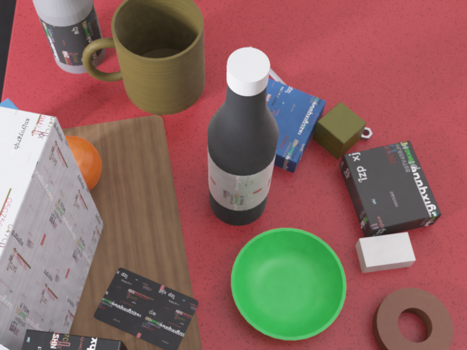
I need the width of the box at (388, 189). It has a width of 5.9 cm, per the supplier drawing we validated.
5.9 cm.
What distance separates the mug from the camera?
53 cm.
